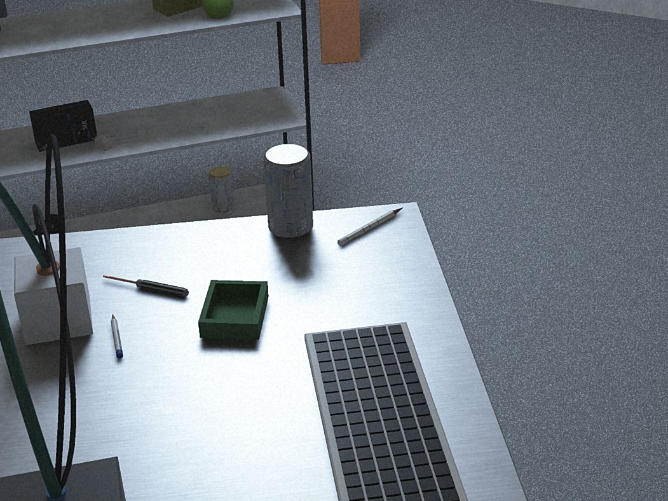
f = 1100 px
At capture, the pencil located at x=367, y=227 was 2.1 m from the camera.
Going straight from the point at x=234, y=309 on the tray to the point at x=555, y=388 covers 1.74 m.
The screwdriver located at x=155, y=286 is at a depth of 1.95 m.
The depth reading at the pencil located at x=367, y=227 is 2.1 m.
